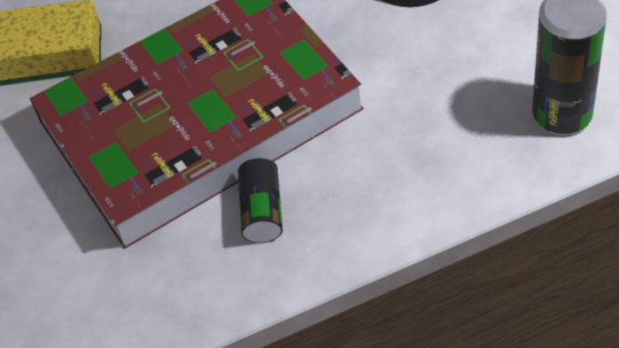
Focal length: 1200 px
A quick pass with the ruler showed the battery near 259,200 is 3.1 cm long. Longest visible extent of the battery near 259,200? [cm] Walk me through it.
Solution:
True size = 3.1 cm (your figure)
There's nothing to calculate: the length is 3.1 cm.
